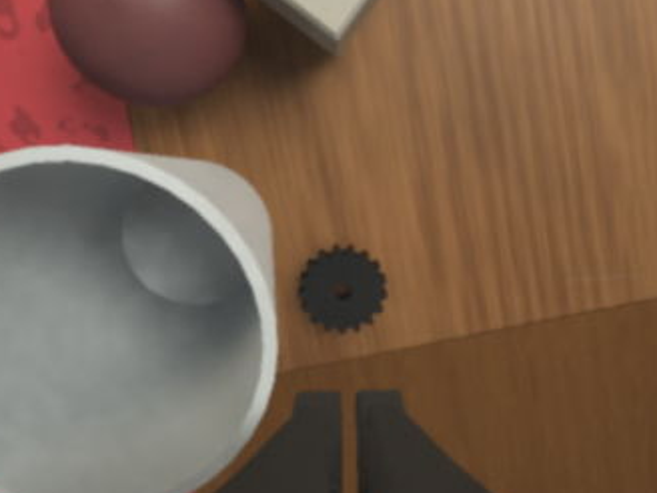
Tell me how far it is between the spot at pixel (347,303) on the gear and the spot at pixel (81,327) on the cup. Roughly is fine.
The distance is about 9 cm.
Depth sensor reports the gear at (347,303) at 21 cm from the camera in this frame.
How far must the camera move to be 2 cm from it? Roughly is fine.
That comes to 19 cm.
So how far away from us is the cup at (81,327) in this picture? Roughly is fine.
Depth: 17 cm.
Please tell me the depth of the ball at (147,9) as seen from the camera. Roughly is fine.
It's 14 cm away.
